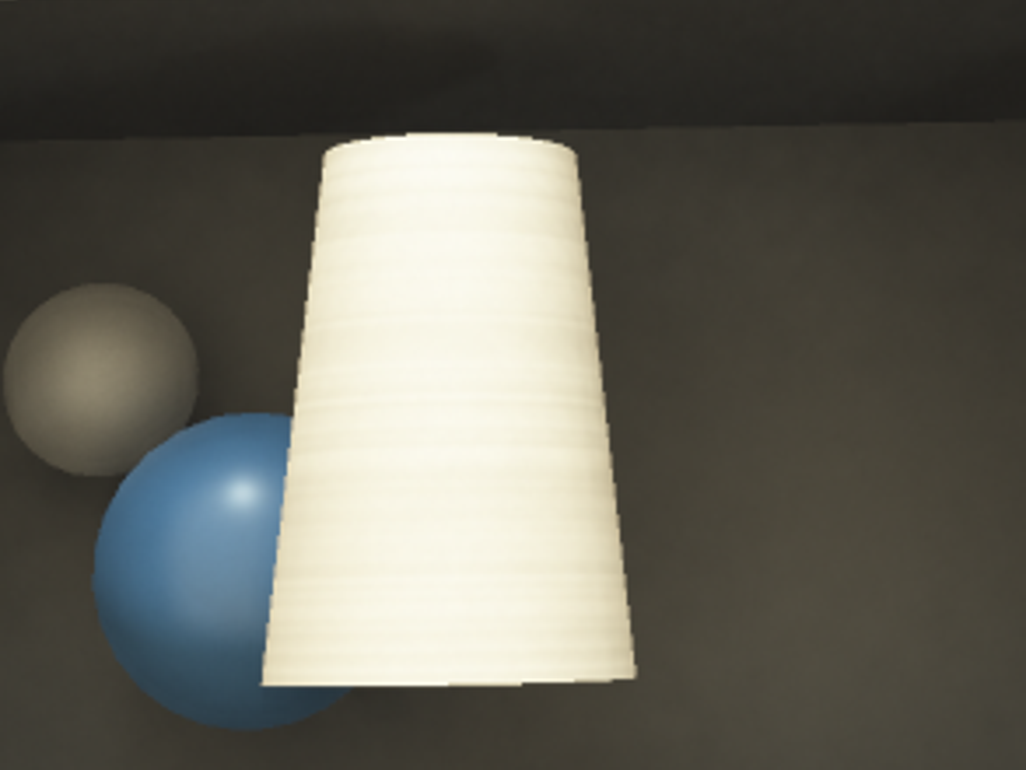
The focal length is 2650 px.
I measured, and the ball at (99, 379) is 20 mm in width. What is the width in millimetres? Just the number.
20
